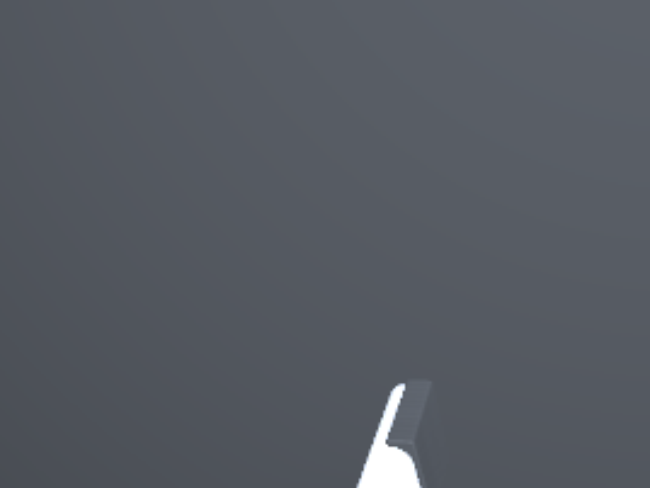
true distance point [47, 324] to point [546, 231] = 11 inches
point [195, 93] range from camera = 10.9 inches
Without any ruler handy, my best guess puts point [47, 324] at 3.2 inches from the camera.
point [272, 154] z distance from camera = 10.9 inches
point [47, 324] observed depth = 15.2 inches
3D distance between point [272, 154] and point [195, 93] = 1.6 inches
